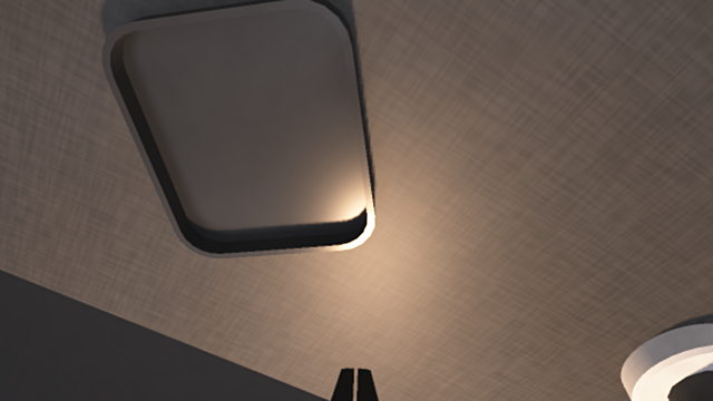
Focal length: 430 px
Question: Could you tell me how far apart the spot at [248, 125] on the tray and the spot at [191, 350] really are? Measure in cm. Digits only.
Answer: 146.7

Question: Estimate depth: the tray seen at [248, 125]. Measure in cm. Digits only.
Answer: 22.5

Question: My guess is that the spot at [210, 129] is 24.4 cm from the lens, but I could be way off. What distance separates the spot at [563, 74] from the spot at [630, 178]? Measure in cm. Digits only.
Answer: 7.5

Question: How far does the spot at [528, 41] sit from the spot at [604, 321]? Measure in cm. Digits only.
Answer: 20.2

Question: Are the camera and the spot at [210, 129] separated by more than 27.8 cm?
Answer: no

